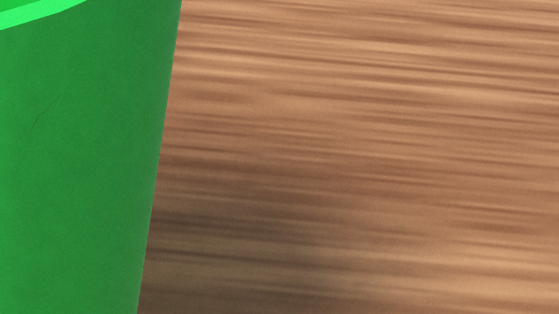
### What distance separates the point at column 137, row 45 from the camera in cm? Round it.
The depth is 14 cm.

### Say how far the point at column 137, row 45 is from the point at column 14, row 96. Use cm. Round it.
It comes to 2 cm.

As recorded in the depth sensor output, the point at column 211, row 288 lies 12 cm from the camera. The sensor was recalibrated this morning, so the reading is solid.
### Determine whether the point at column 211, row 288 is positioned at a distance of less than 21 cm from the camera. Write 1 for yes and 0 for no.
1

